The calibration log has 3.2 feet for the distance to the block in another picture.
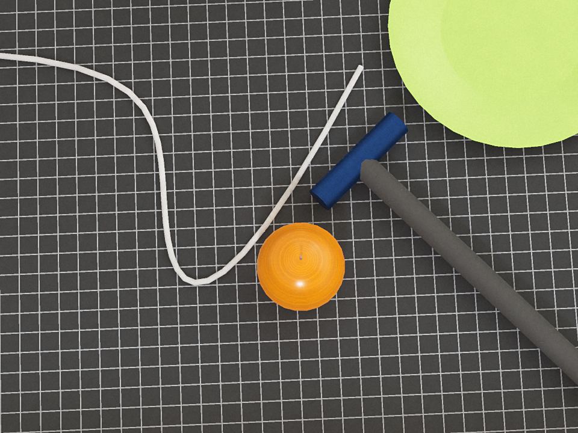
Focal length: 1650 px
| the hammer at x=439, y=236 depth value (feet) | 5.1 |
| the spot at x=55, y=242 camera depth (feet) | 5.2 |
